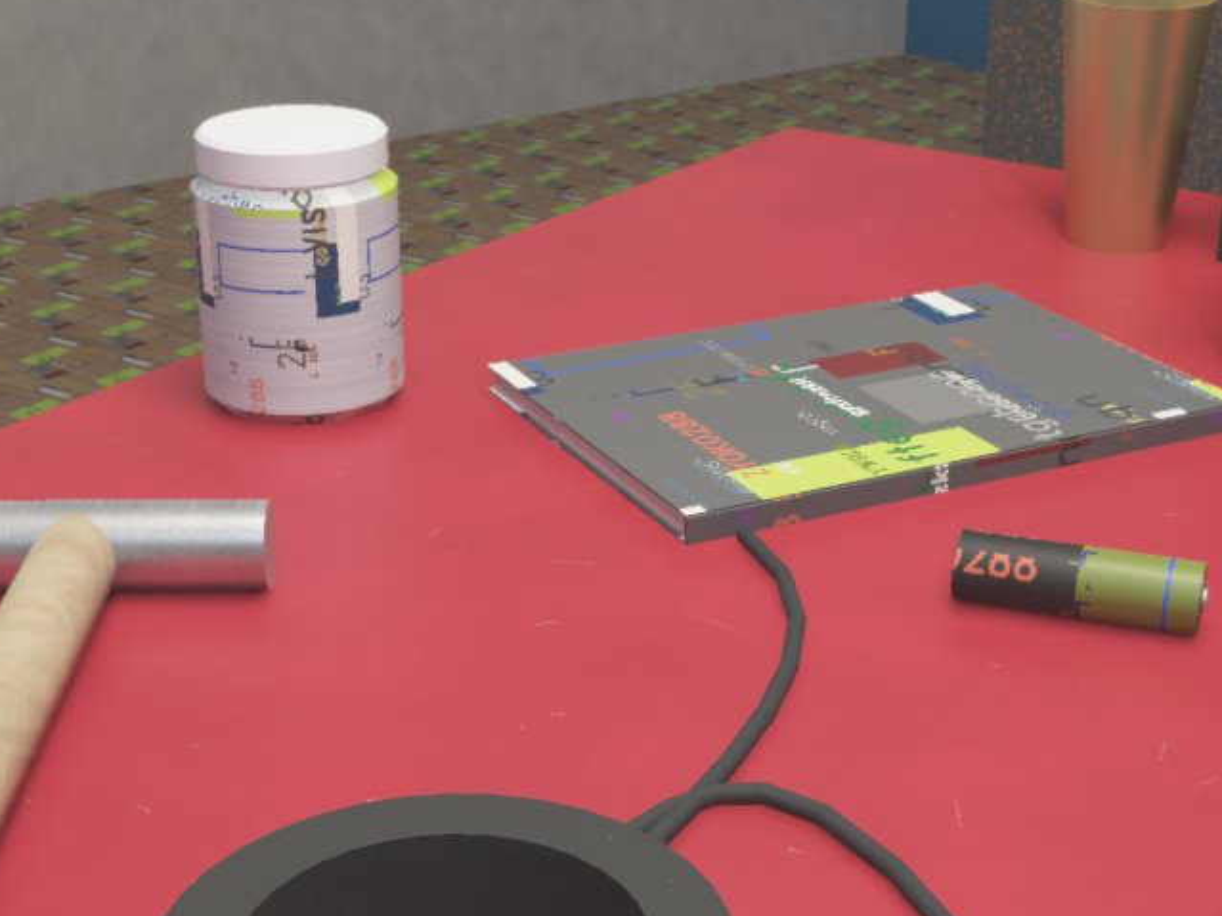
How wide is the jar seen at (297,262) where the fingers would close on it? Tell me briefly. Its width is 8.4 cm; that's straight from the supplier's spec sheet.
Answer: Using the given value, 8.4 cm.
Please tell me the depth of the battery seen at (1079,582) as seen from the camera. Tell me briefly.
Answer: It's 74 cm away.
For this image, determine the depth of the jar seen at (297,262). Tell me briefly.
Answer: The camera is 88.7 cm from the jar seen at (297,262).
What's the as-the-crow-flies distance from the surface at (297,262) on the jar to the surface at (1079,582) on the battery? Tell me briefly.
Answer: Straight line: 35.1 cm.
